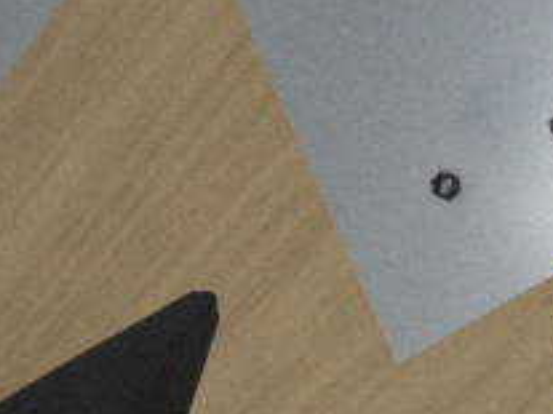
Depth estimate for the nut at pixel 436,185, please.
22.7 cm.
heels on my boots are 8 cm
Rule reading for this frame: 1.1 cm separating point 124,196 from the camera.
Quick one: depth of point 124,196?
1.1 cm can't be right. It looks like about 33.4 cm.
